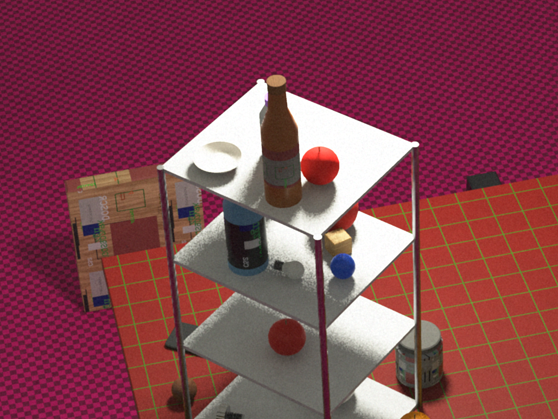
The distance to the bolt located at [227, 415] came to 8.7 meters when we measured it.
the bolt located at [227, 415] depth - 8.7 meters
